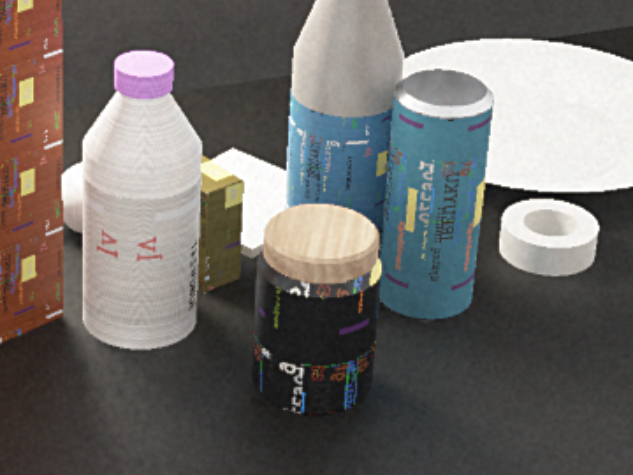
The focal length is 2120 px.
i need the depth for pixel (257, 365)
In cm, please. 109.4
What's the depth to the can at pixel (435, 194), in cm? 113.3
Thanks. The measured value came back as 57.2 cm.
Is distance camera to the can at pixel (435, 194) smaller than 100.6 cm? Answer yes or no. Yes.
